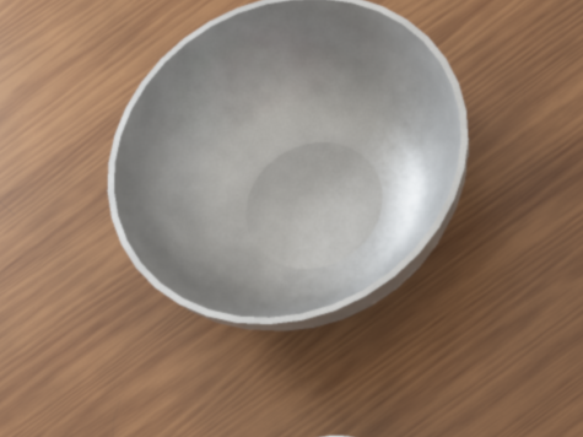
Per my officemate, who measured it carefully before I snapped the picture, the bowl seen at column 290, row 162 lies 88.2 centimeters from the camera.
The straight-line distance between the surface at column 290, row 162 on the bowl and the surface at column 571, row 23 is 15 centimeters.
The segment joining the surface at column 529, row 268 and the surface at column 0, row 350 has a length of 25.8 centimeters.
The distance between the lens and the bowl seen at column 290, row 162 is 88.2 centimeters.
